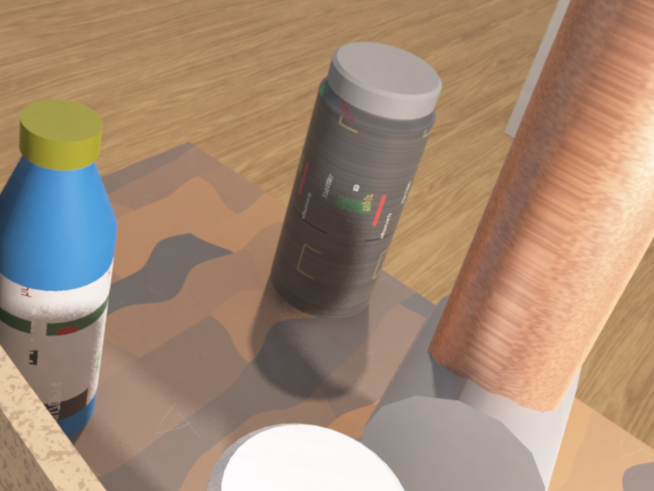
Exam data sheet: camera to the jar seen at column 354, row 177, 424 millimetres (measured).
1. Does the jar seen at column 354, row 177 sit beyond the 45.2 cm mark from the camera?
no
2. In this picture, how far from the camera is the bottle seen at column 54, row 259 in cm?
31.8
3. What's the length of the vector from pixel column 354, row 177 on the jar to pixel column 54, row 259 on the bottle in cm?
15.8
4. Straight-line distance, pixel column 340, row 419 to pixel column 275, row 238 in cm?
13.9
